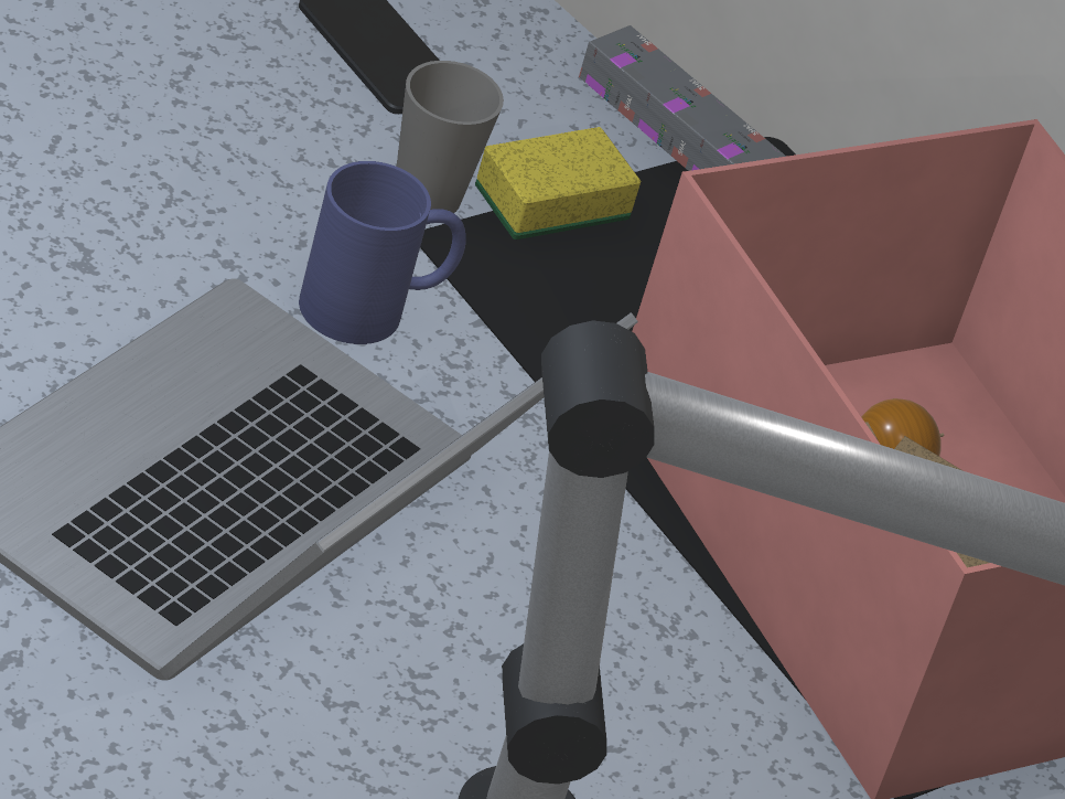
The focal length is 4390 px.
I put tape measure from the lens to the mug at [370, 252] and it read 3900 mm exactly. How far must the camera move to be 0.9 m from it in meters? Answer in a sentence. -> That would be 3 m.
